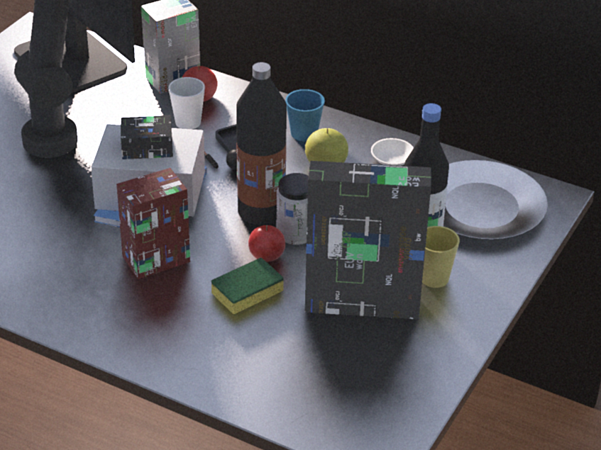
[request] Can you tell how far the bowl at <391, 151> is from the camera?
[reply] Roughly 2.77 metres
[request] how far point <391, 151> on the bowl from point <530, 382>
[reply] Roughly 1.03 metres
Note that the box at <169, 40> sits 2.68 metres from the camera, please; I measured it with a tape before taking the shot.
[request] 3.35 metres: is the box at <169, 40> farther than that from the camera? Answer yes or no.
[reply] No
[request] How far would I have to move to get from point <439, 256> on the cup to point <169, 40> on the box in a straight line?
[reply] Roughly 0.74 metres
